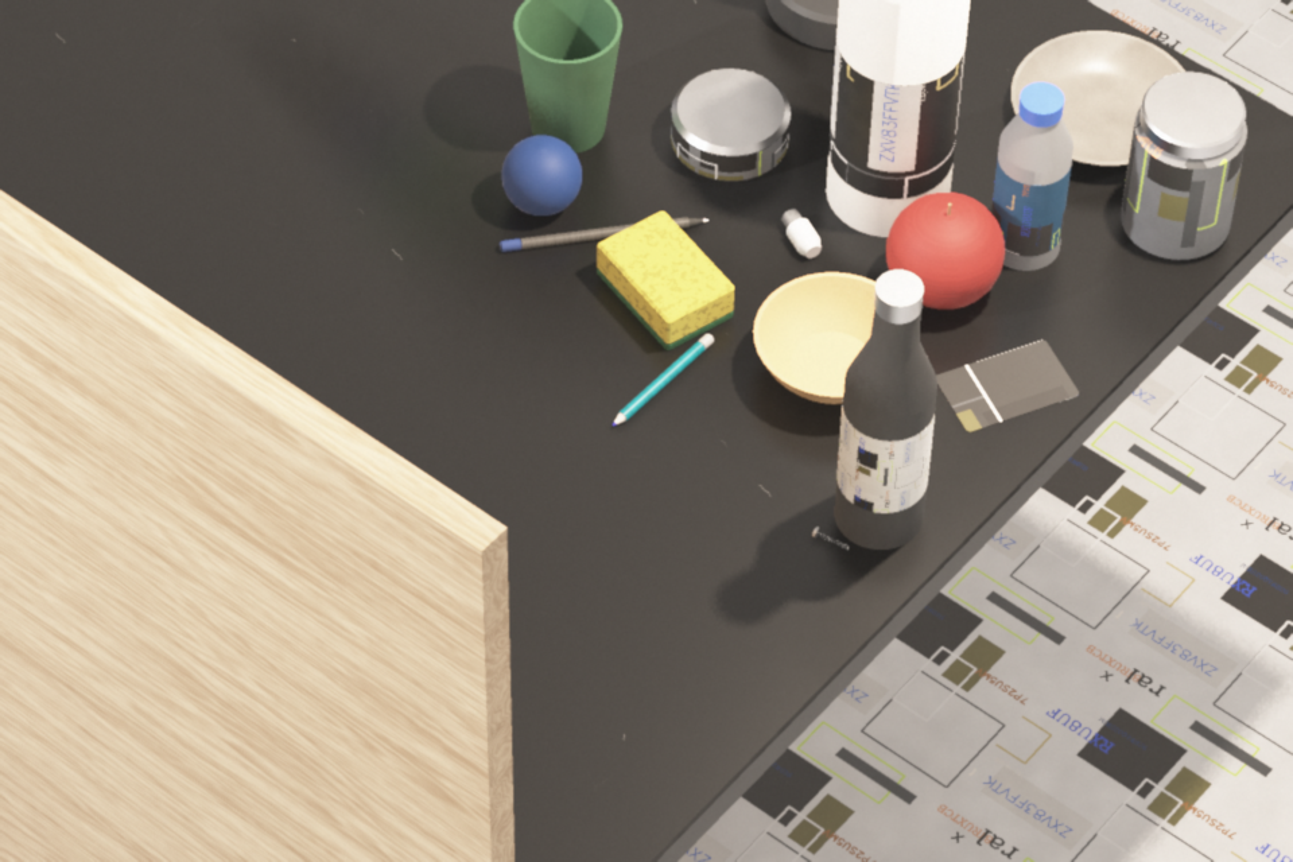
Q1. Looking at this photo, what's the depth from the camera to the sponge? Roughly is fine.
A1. 9 feet

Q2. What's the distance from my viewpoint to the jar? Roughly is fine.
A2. 9 feet

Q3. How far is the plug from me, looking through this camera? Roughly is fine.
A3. 10 feet

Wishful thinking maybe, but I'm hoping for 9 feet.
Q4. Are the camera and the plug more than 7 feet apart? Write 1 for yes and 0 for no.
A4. 1

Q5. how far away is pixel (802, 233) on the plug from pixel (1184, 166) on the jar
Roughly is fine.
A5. 1 foot

